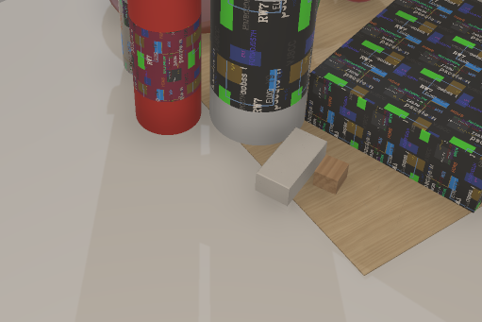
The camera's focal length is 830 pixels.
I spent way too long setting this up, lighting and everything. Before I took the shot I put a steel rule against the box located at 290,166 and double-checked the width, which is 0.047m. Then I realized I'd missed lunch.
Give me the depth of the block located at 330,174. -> 0.892m
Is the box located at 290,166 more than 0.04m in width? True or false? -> true
